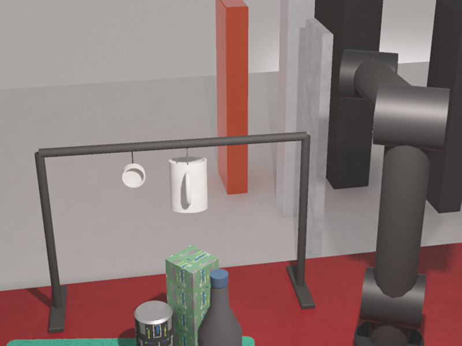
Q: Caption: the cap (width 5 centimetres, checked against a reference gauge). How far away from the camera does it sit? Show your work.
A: Actual span ≈ 5.0 cm (given)
Edge pixels: (122, 175), (145, 175)
Apparent span = 145 - 122 = 23 px
Focal length ≈ 780 px
Depth = focal length · actual span / apparent span = 780 · 5.0 / 23 = 169.6 cm
